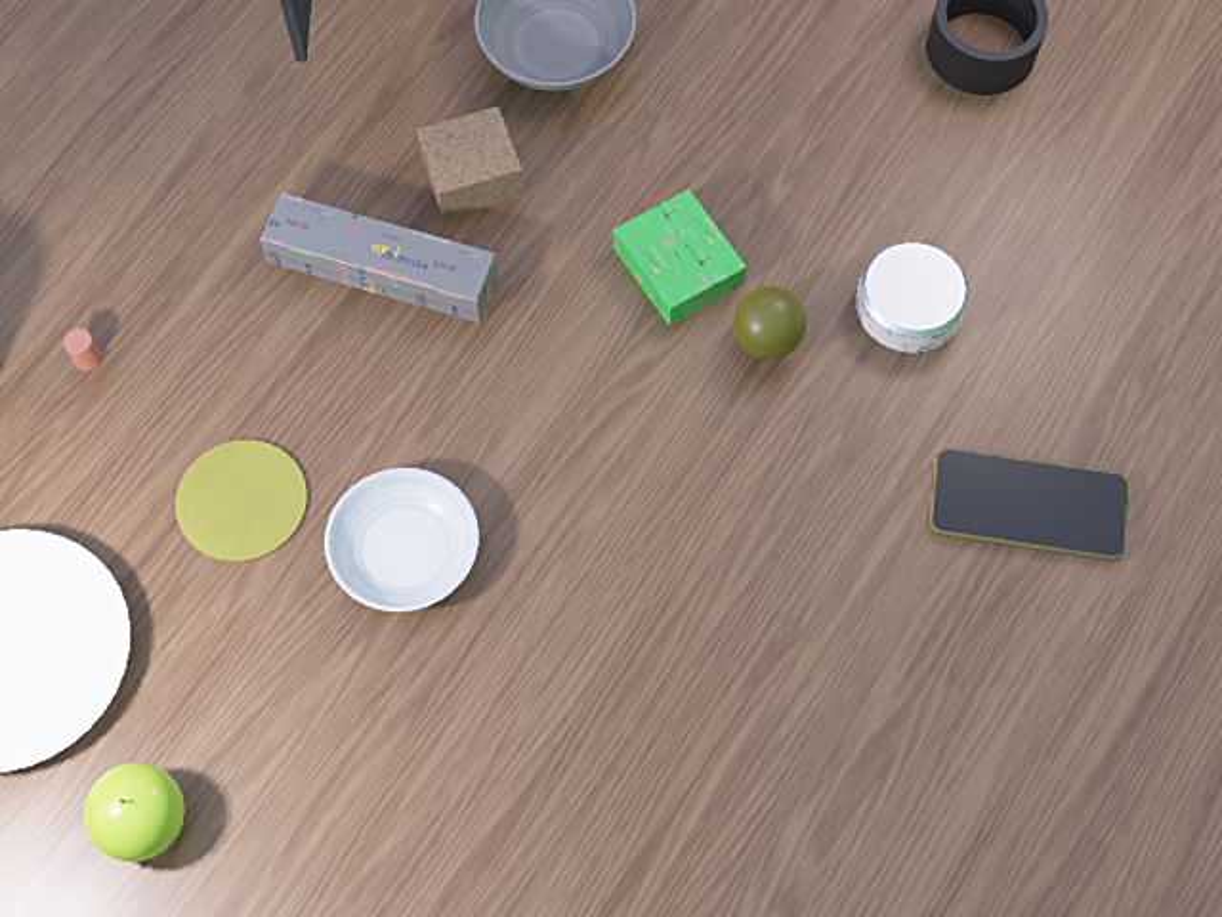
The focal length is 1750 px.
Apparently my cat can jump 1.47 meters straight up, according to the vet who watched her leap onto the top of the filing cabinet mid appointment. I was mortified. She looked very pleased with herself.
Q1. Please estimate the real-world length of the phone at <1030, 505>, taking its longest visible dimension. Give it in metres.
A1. Roughly 0.14 meters

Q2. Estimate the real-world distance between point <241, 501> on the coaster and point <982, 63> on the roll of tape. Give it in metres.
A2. Roughly 0.69 meters

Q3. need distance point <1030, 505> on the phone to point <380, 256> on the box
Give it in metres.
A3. Roughly 0.53 meters

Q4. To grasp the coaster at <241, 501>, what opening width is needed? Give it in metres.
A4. Roughly 0.1 meters

